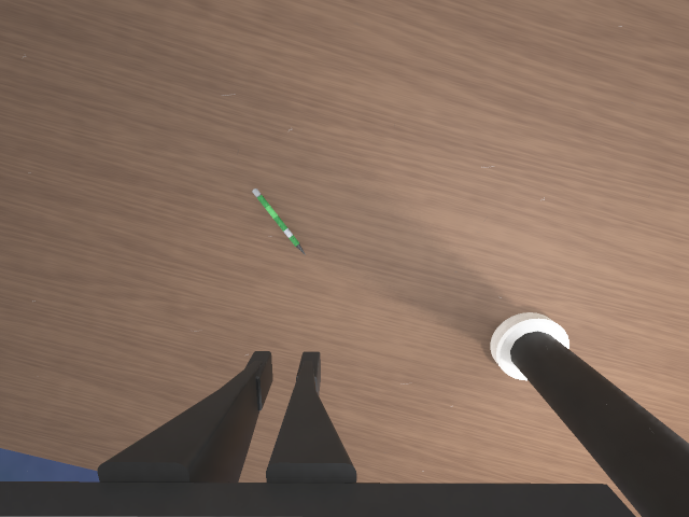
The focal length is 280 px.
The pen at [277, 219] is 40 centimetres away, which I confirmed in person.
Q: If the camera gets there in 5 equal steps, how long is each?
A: 8 centimetres
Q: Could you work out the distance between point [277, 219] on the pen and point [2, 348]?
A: 55 centimetres
